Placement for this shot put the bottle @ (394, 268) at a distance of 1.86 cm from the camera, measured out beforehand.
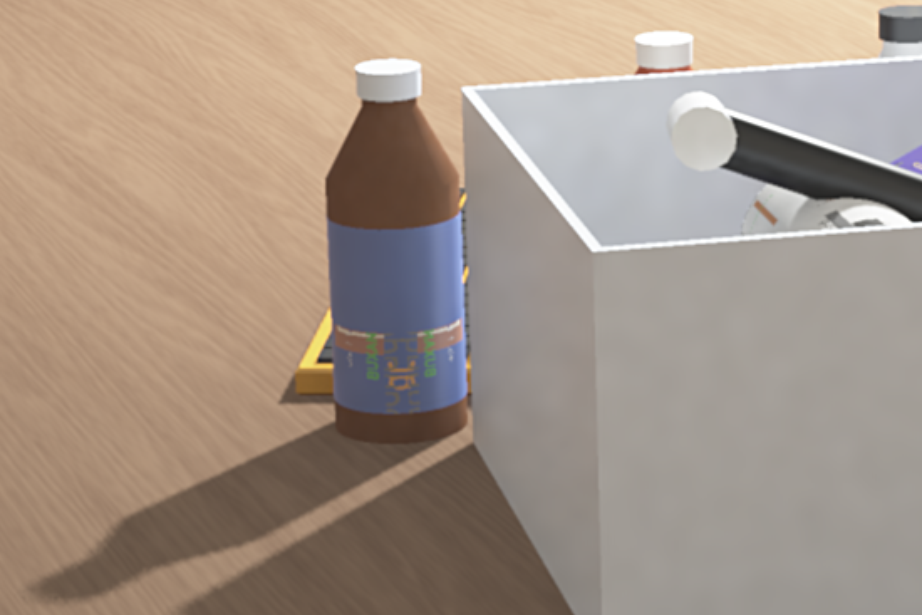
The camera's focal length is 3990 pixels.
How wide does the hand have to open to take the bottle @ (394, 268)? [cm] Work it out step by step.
1.86 cm can't be right, so I'll go by the picture.
Depth ≈ 186.1 cm
Endpoints: (329, 254), (461, 249)
Span in the image = √((461 − 329)² + (254 − 249)²) = 132 px
Real span = depth × span in the image ÷ focal length = 186.1 × 132 ÷ 3990 = 6.2 cm
